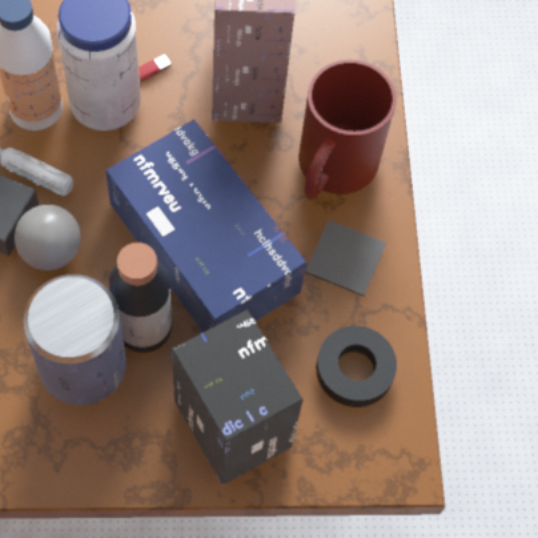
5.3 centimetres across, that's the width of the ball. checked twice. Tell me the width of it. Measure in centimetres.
5.3 centimetres

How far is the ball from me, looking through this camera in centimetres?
about 101.8 centimetres

